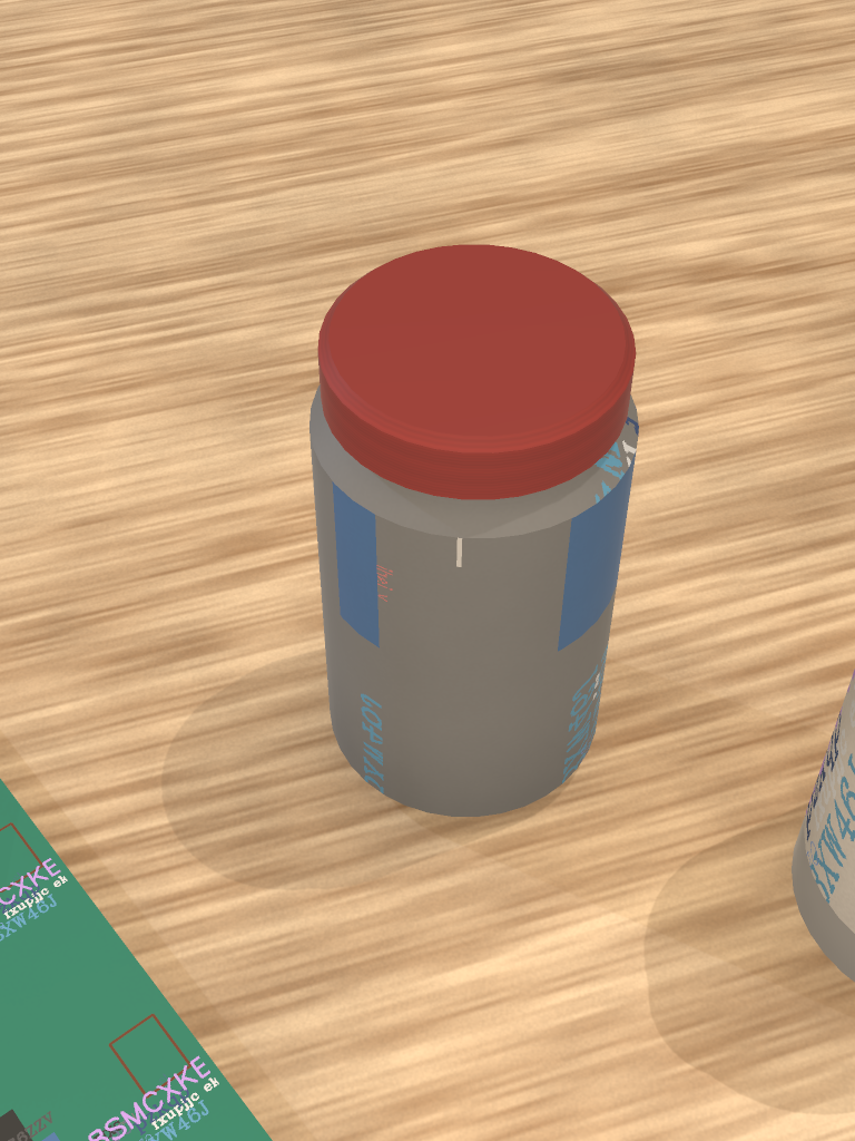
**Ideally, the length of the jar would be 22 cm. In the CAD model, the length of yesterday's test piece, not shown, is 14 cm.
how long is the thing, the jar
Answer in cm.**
12.1 cm

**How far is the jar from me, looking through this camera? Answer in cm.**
26.6 cm

